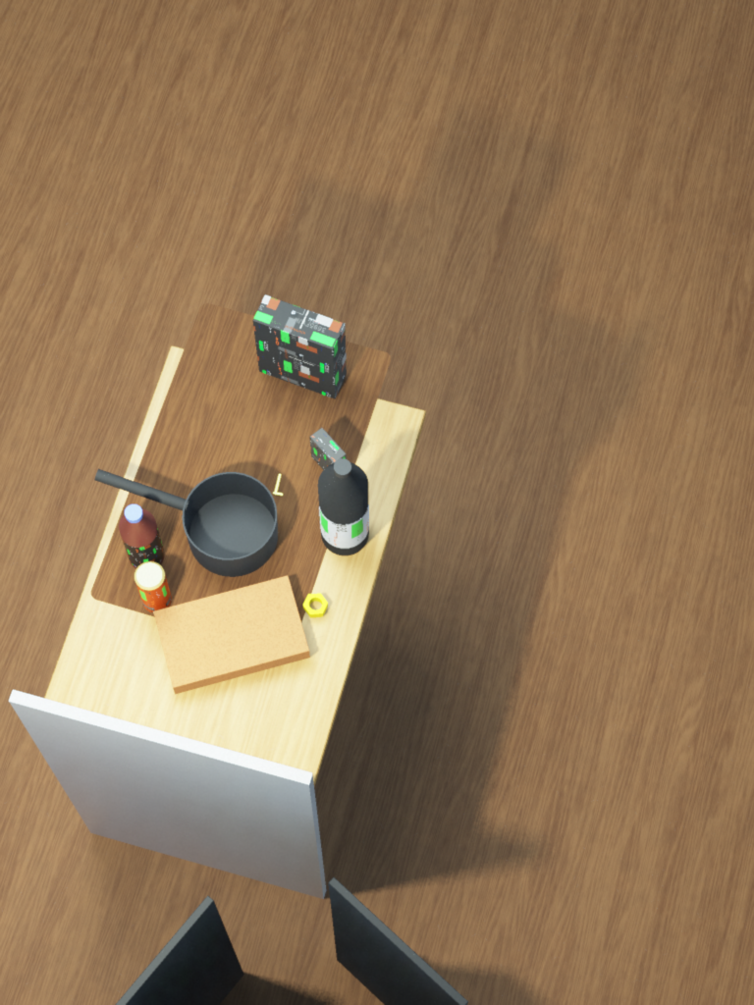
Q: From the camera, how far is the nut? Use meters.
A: 3.48 meters.
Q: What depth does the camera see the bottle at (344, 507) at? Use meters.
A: 3.3 meters.
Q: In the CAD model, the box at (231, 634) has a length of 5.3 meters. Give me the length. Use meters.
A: It looks closer to 0.25 meters, so I'd double-check that 5.3 meters.
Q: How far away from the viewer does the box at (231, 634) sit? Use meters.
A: 3.42 meters.
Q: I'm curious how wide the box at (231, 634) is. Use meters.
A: 0.15 meters.
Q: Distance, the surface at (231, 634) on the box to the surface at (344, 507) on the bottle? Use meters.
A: 0.32 meters.
